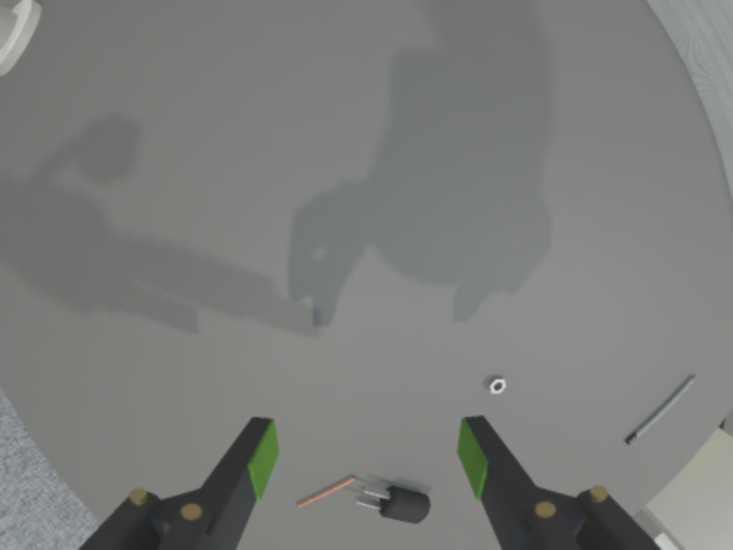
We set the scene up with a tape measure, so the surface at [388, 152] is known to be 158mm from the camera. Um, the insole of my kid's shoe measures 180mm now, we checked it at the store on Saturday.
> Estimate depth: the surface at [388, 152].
158mm
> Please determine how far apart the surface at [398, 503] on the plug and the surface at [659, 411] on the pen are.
258mm
